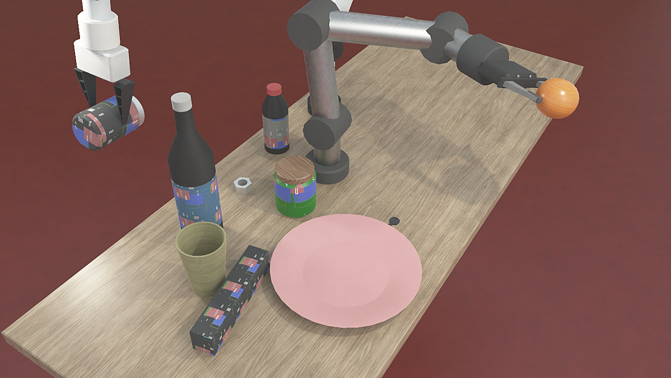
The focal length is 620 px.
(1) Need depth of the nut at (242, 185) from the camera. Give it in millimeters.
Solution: 1242 mm.
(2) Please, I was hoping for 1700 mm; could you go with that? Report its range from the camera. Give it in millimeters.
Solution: 1242 mm.
